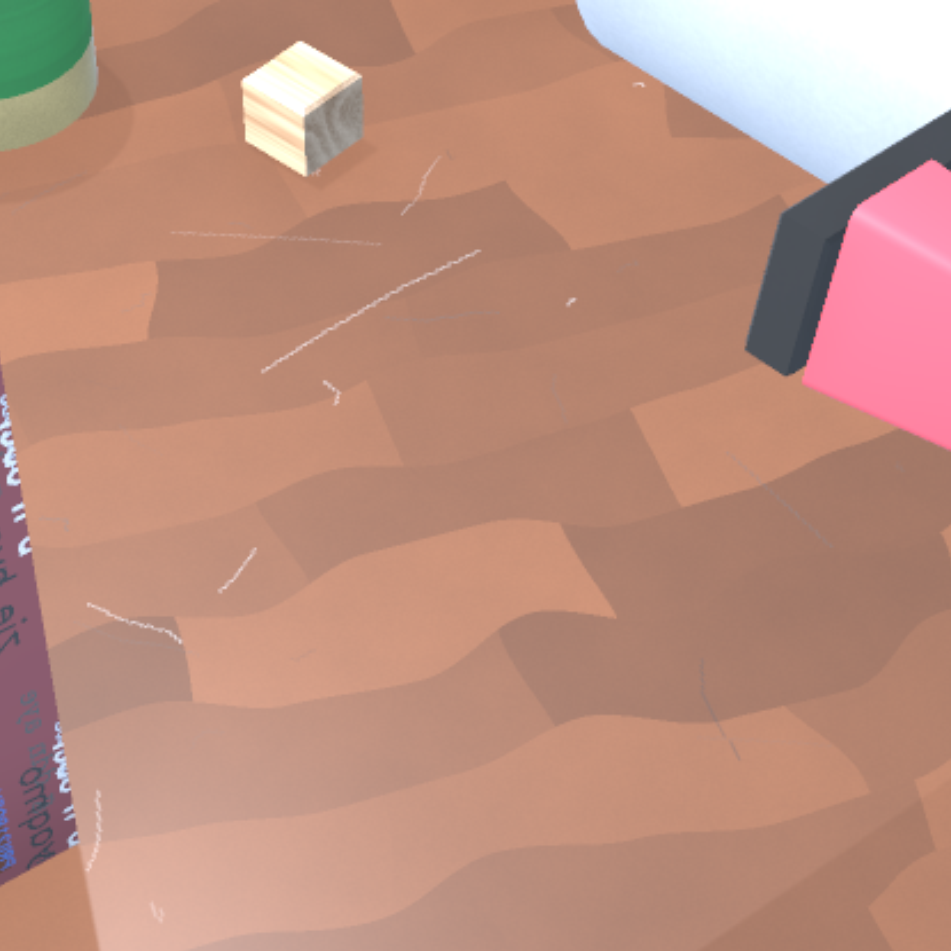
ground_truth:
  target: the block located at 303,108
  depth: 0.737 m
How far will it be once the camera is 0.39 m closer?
0.347 m

